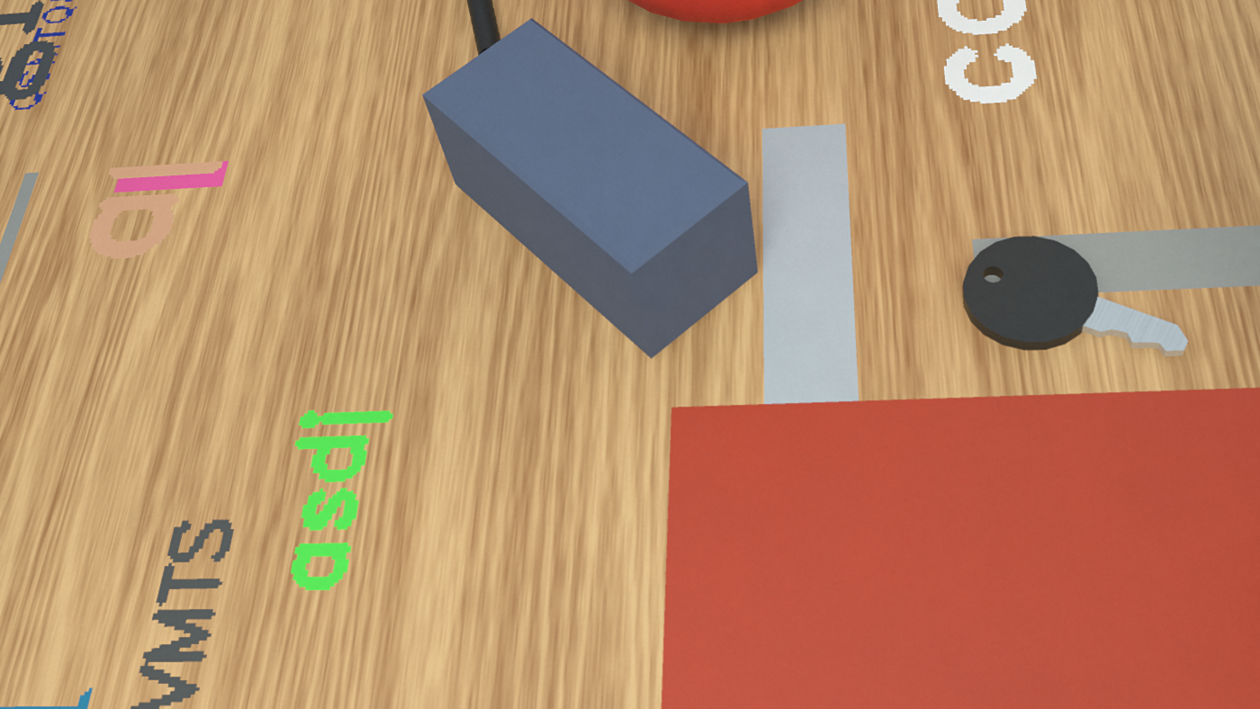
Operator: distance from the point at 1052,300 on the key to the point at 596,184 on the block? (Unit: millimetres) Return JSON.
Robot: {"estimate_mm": 94}
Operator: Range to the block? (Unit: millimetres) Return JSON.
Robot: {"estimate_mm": 283}
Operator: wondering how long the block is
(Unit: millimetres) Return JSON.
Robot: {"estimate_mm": 74}
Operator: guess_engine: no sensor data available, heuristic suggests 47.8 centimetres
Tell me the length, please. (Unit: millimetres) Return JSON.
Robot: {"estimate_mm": 74}
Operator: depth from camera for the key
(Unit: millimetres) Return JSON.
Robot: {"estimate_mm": 288}
